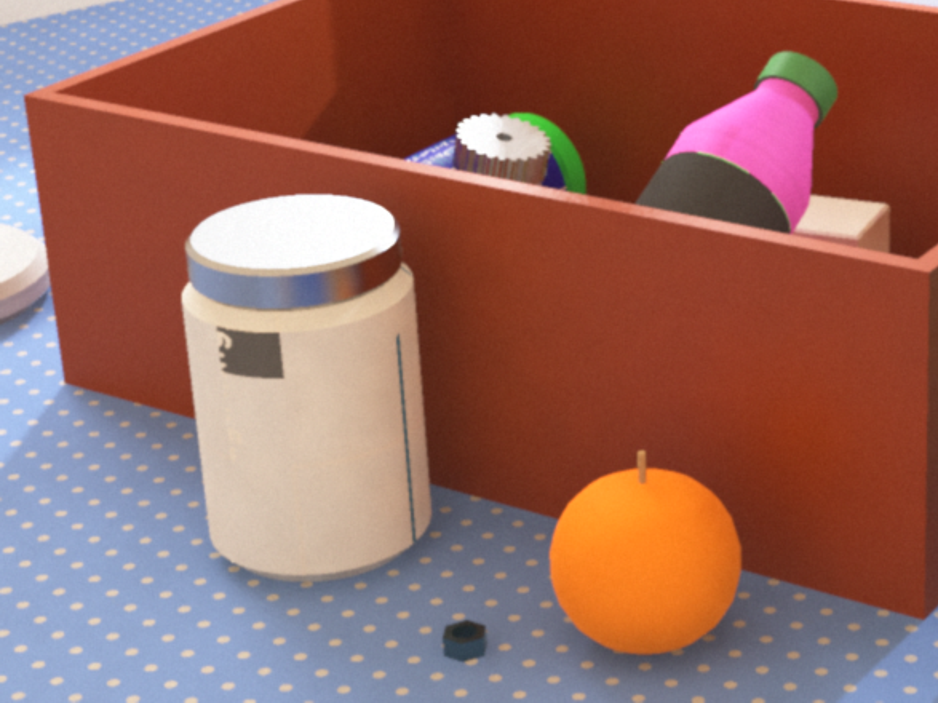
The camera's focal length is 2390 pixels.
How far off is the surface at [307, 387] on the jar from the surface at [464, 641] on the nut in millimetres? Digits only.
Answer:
96
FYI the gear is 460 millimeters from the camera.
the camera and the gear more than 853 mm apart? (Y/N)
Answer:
N.
